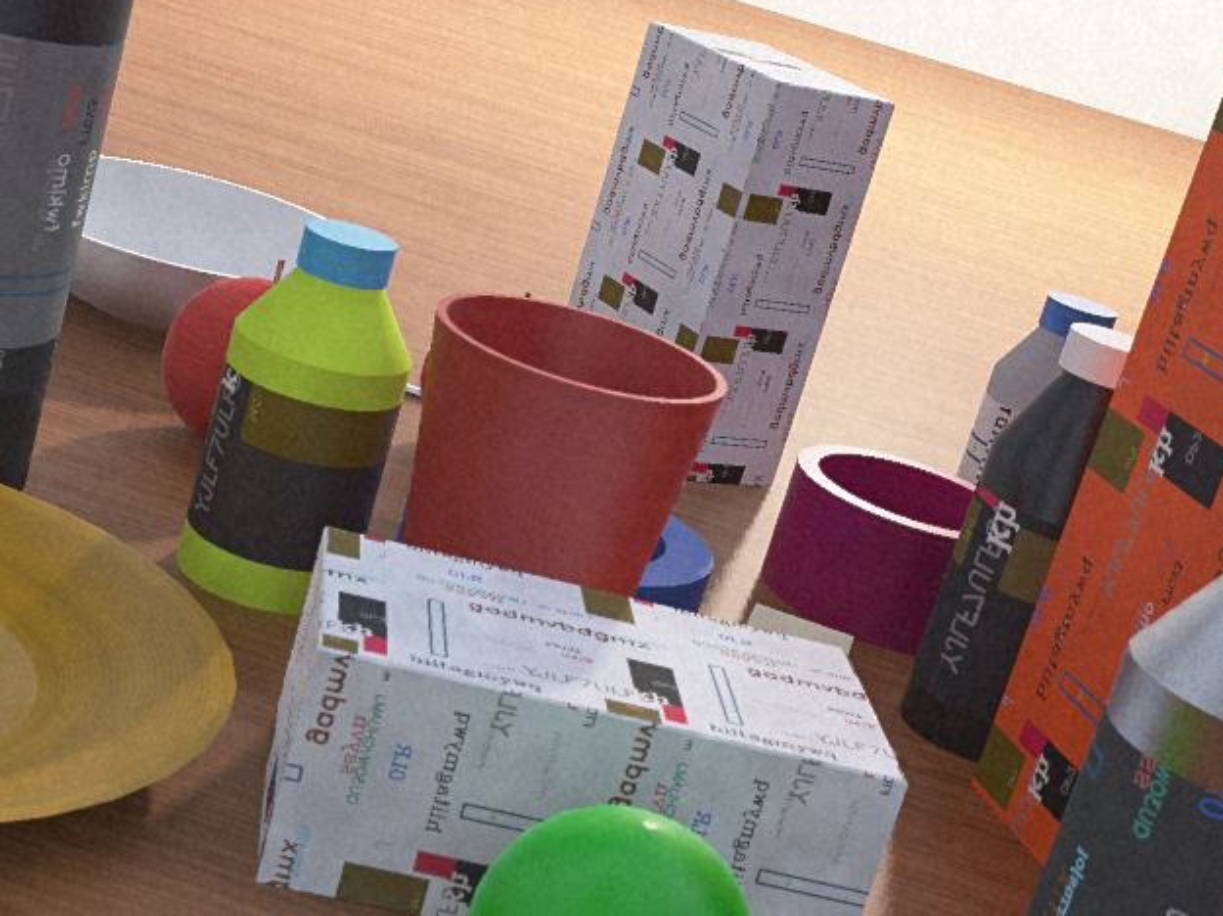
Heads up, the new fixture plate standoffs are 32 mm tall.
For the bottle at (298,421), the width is 56 mm.
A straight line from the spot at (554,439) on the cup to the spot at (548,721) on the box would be 121 mm long.
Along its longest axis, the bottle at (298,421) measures 125 mm.
